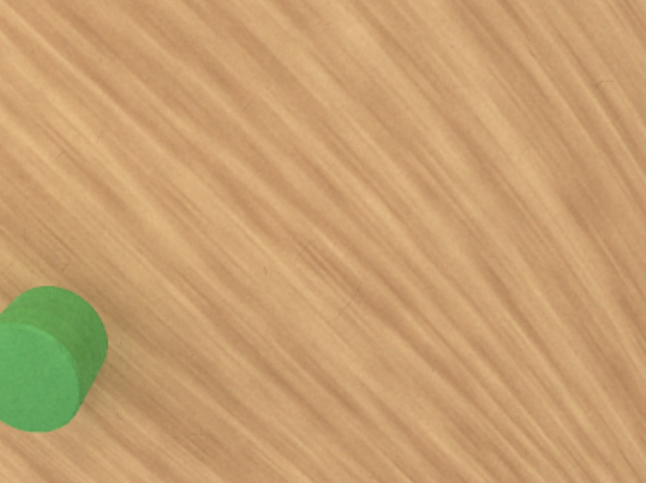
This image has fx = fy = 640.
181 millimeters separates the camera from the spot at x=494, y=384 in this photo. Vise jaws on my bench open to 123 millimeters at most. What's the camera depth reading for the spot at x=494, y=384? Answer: 181 millimeters
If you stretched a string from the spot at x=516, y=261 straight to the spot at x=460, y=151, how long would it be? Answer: 35 millimeters
